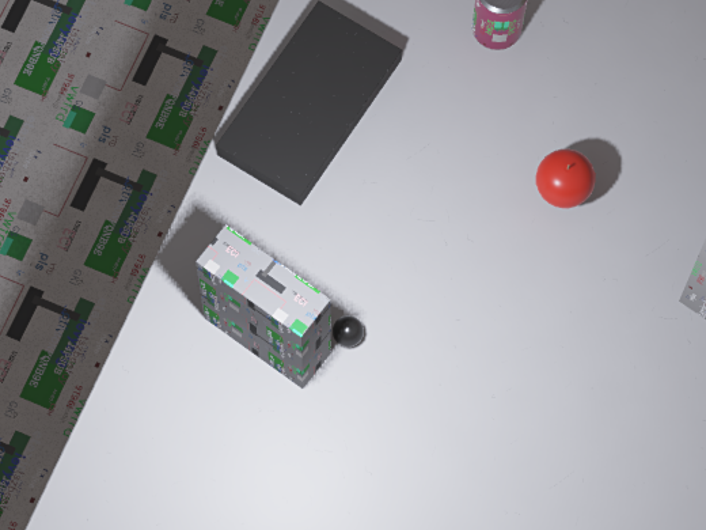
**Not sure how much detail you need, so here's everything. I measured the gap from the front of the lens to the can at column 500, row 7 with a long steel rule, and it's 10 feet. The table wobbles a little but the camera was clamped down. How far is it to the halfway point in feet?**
5 feet

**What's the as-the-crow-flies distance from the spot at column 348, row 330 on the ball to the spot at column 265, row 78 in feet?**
~1 foot

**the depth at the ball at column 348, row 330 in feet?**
~10 feet

